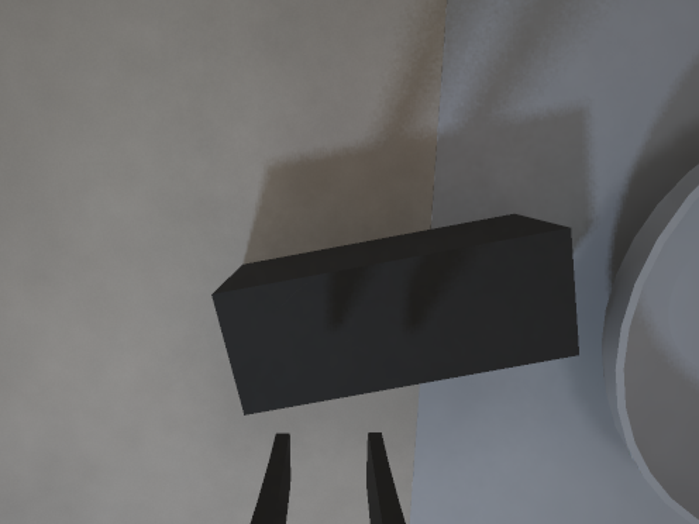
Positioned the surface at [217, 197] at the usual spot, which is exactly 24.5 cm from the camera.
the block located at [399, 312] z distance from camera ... 19.3 cm
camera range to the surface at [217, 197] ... 24.5 cm
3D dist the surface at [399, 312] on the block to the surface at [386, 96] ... 11.7 cm
